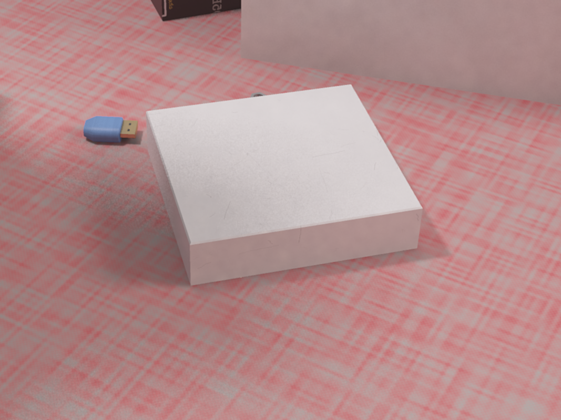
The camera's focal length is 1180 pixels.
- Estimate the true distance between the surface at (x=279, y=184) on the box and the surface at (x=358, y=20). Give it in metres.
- 0.16 m
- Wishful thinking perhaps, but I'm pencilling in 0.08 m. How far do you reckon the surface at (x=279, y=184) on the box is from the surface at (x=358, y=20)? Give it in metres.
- 0.16 m
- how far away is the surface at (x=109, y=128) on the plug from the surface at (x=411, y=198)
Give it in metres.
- 0.19 m
